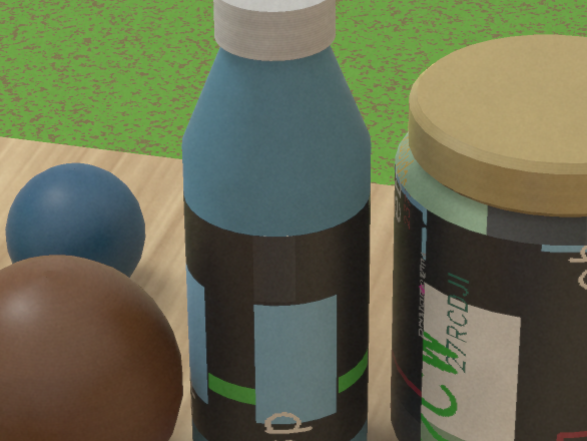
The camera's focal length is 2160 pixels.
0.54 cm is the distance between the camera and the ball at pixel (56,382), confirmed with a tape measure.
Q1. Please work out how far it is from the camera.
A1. That 0.54 cm doesn't fit this picture. I'd estimate 0.538 metres.

